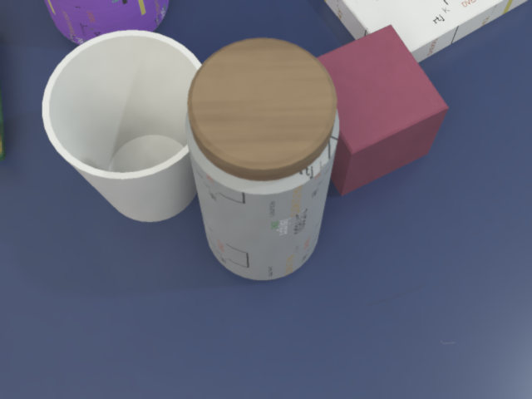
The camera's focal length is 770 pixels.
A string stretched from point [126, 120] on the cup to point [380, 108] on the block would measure 5.5in.
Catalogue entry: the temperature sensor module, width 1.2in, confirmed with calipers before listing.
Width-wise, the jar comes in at 2.2in.
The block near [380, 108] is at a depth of 15.4in.
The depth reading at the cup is 16.8in.
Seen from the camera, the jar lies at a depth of 11.2in.
